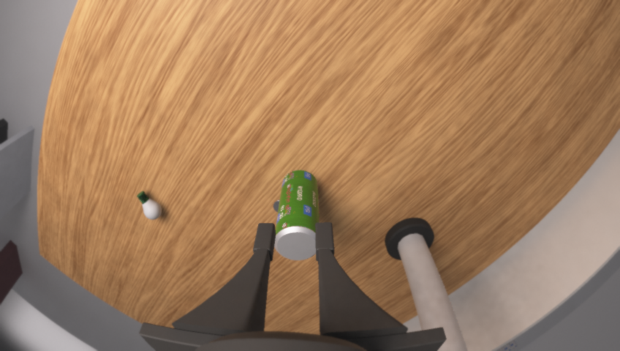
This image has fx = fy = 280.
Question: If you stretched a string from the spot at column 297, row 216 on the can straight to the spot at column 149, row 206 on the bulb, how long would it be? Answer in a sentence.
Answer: My estimate is 10.8 inches.

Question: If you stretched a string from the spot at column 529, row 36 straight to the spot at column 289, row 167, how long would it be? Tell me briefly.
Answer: 16.9 inches

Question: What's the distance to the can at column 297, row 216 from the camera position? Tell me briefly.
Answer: About 12.3 inches from the camera.

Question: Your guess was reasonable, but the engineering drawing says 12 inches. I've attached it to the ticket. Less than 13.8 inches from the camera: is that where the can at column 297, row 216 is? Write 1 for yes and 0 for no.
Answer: 1

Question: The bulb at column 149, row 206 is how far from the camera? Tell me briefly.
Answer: Depth: 15.9 inches.

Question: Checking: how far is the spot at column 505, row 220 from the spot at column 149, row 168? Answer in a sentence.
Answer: I get 25.8 inches.

